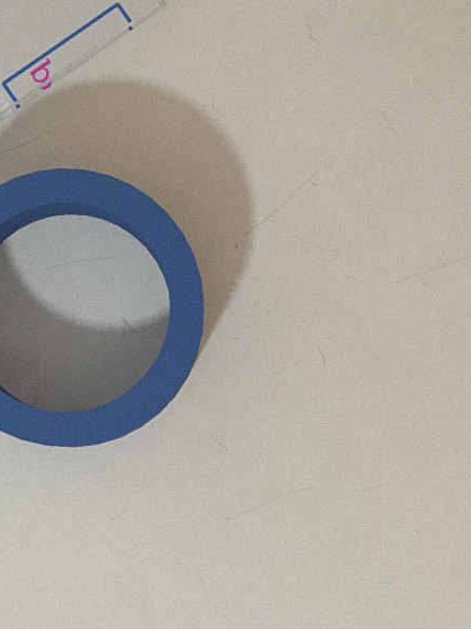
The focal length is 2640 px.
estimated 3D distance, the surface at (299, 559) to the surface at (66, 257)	0.144 meters
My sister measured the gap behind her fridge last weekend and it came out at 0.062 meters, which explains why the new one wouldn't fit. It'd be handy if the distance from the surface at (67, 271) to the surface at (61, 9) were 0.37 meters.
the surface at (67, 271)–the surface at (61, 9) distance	0.099 meters
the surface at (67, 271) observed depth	1.003 meters
